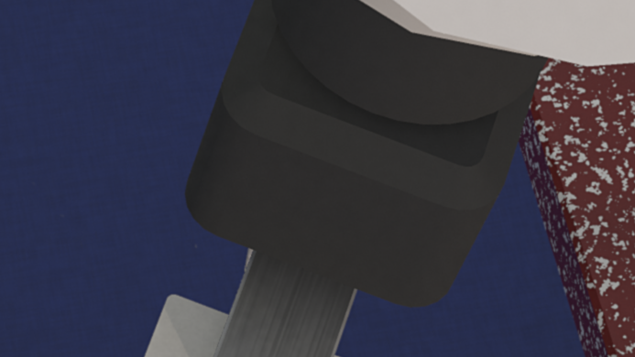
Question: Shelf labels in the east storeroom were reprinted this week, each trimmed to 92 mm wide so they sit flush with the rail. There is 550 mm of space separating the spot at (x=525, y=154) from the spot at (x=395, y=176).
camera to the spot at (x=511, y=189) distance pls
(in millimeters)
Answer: 1874 mm

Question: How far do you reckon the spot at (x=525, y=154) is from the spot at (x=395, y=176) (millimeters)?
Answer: 550 mm

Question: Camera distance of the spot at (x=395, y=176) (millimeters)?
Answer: 460 mm

